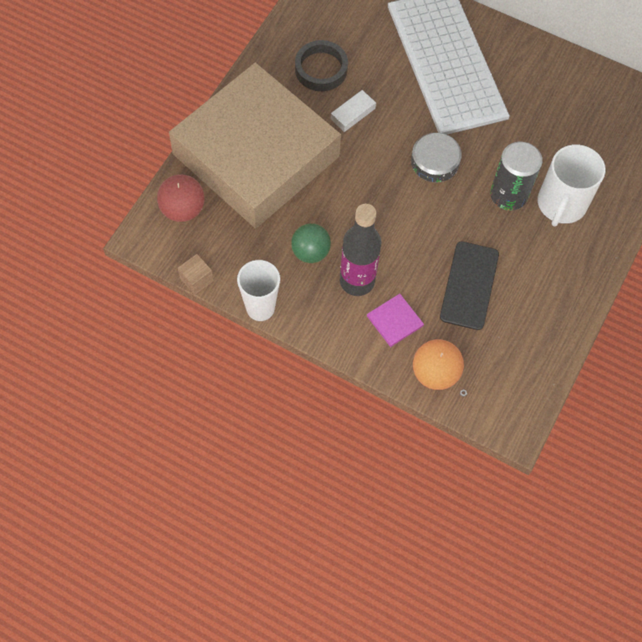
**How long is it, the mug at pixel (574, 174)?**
Roughly 13 centimeters.

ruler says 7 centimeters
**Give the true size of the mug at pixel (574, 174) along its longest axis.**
7 centimeters, as you mentioned.

